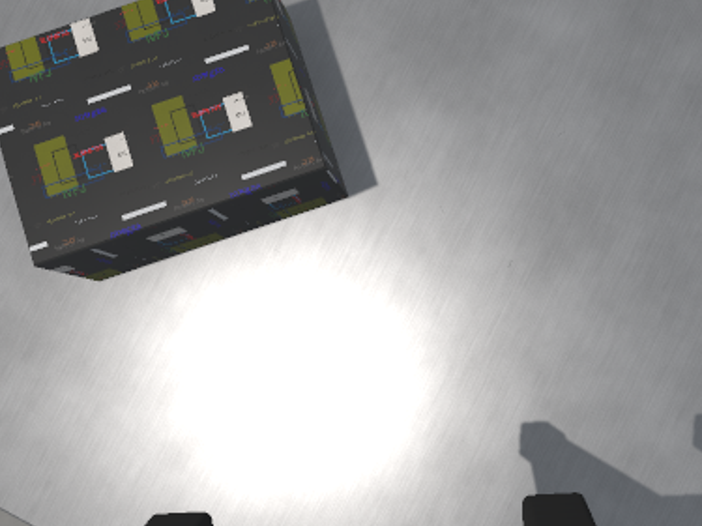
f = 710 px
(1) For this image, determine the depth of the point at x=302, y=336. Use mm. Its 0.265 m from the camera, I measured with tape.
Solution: 265 mm.
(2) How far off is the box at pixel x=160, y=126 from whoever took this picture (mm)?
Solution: 242 mm.
